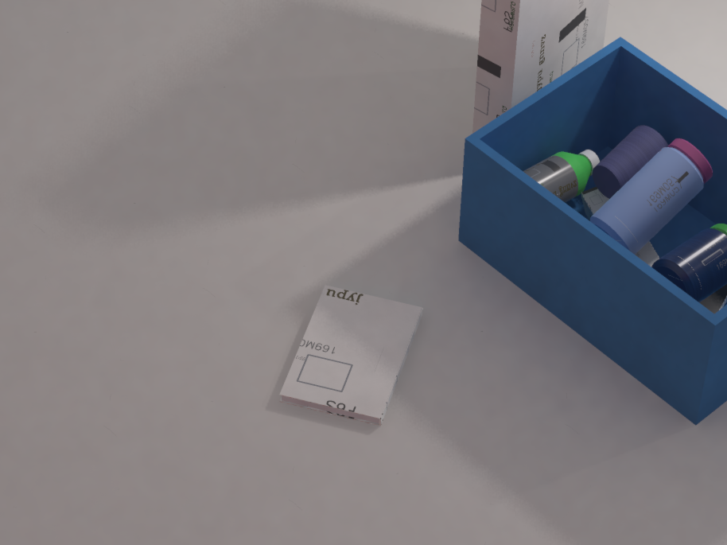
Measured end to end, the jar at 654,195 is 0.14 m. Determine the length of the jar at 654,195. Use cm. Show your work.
Physical size ≈ 14.0 cm (as stated)
Answer: 14.0 cm
